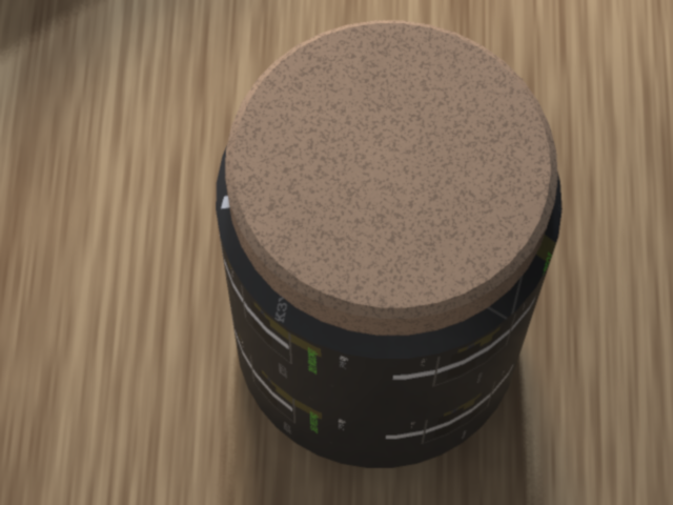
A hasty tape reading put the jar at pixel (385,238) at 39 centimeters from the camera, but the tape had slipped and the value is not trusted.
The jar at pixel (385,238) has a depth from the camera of 37.5 centimeters.
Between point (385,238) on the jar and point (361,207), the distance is 1 centimeter.
